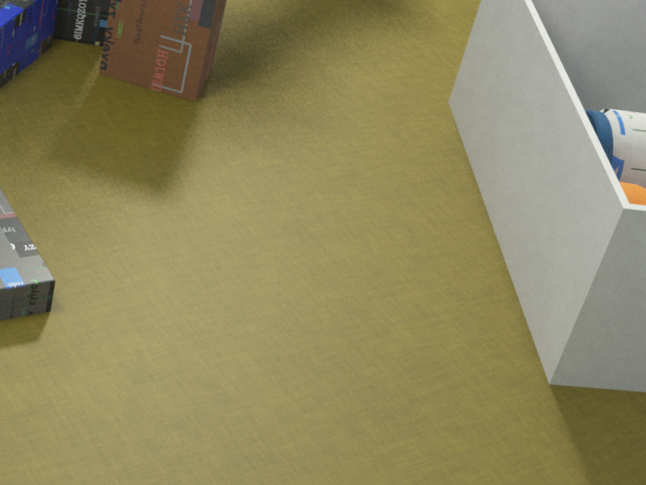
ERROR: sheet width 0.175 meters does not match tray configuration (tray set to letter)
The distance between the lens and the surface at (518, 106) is 1.292 meters.
